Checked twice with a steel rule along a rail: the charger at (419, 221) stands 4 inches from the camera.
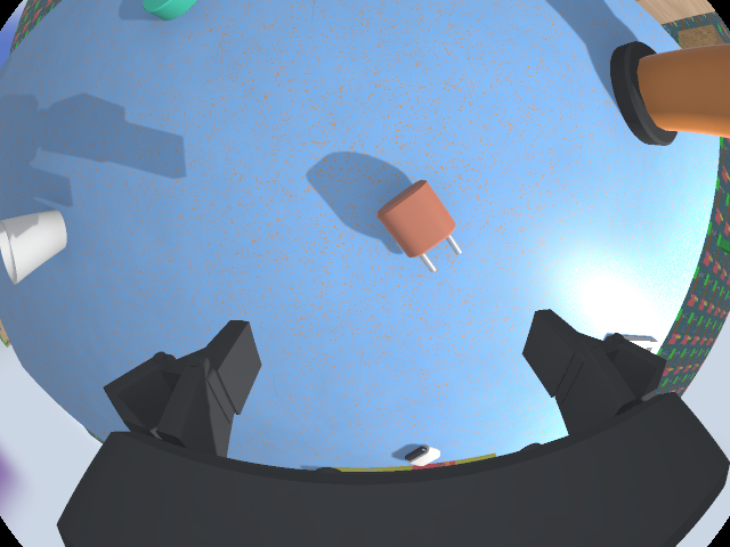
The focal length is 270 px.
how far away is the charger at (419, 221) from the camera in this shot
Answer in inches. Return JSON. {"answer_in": 4}
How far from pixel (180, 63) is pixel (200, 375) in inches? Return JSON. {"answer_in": 5.9}
